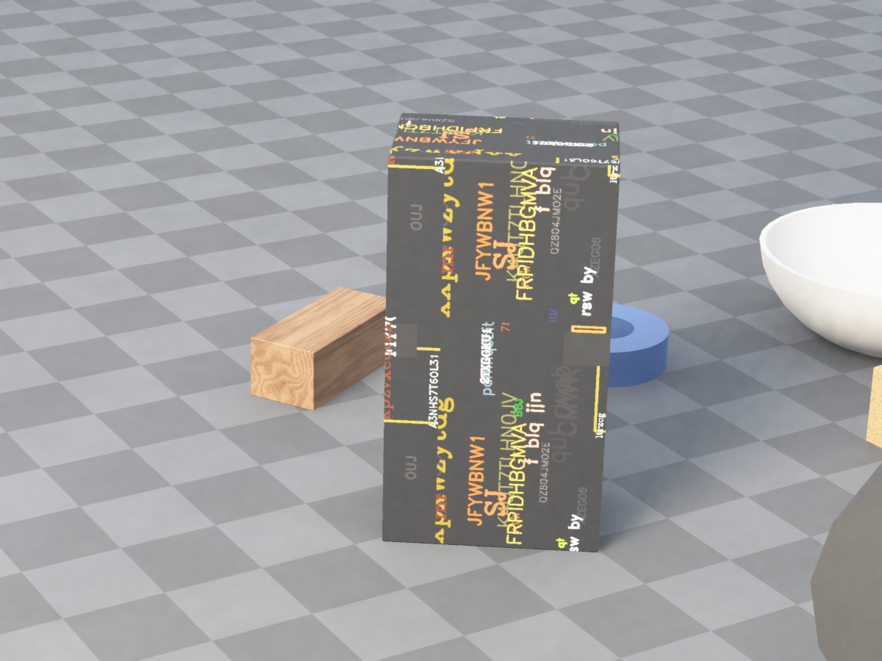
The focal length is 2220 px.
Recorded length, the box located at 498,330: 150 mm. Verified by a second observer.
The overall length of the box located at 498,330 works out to 150 mm.
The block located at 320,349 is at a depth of 877 mm.
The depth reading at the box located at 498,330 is 747 mm.
